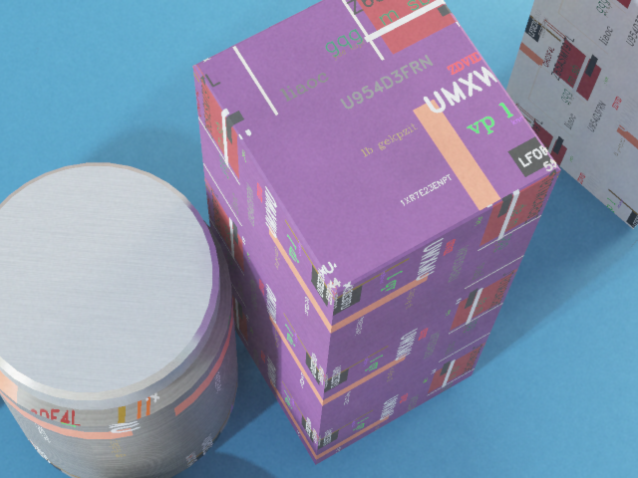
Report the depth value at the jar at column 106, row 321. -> 0.472 meters
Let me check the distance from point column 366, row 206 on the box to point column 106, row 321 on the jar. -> 0.109 meters
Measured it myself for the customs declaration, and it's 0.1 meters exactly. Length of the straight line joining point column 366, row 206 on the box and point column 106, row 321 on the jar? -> 0.1 meters
